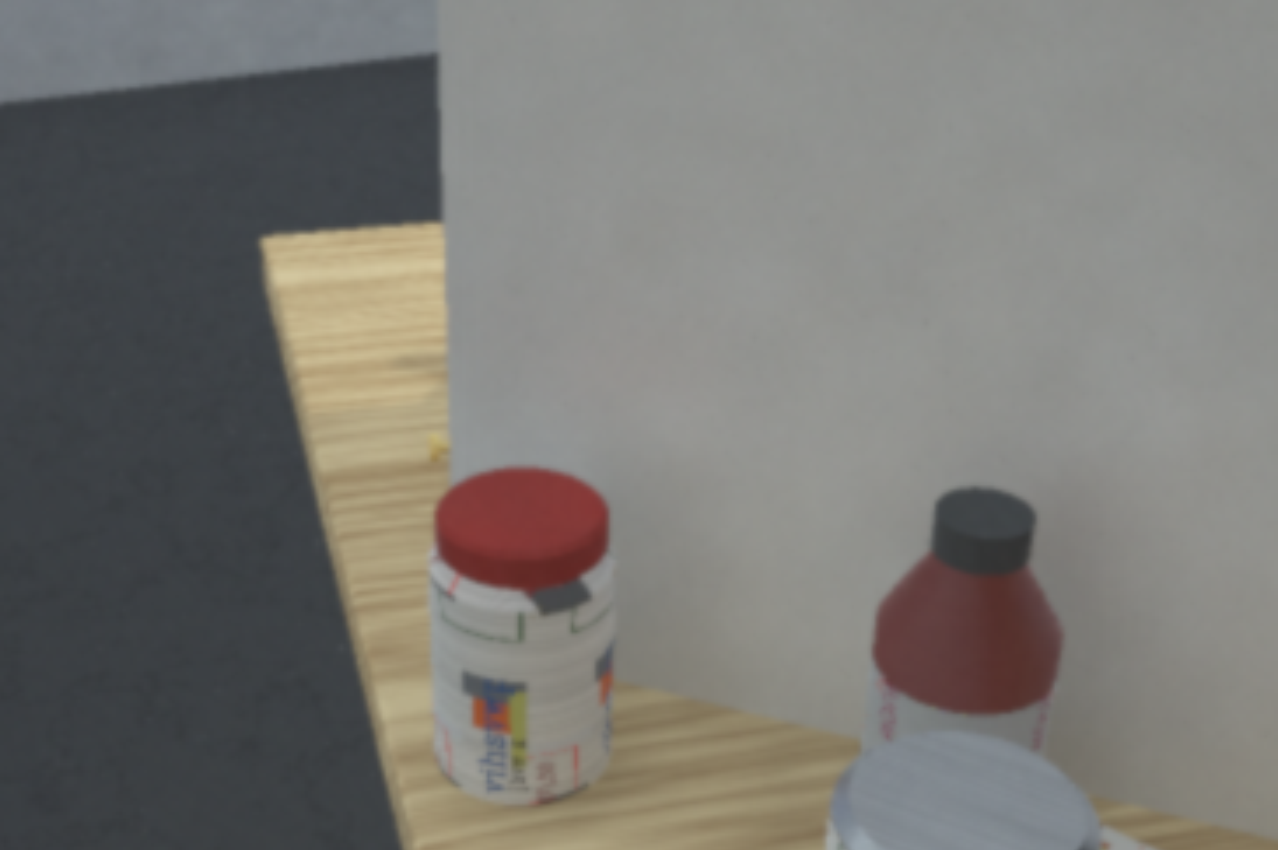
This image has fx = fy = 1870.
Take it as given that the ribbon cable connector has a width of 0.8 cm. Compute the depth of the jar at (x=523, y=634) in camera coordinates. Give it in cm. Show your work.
Actual size ~ 5.9 cm
Opposite edges: (432, 636), (610, 636)
Size in pixels = 610 - 432 = 178 px
Depth = focal length * actual size / size in pixels = 1870 * 5.9 / 178 = 62.0 cm
